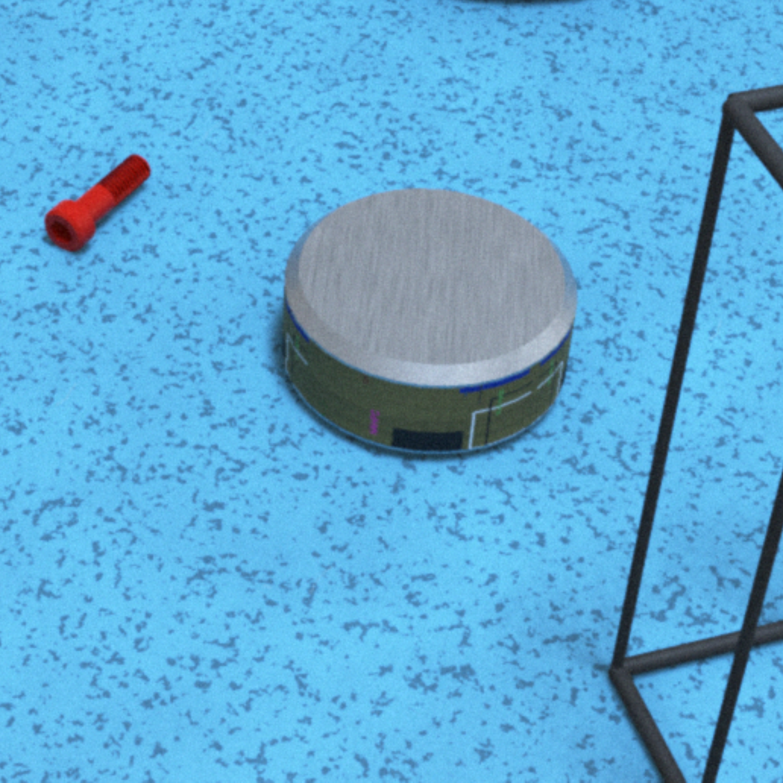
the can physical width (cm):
8.2
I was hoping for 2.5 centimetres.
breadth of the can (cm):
8.2
